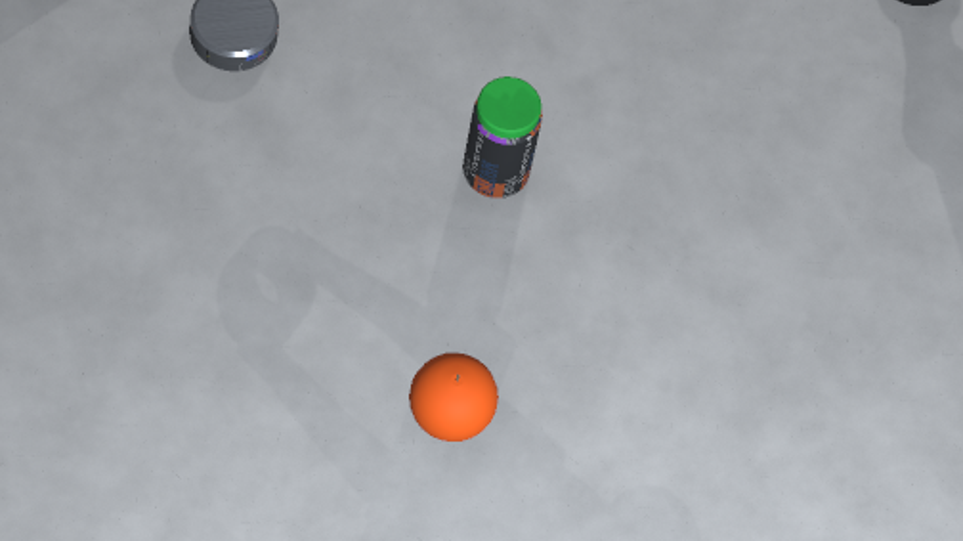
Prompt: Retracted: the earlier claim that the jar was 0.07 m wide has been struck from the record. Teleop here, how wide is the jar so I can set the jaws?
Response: 0.06 m

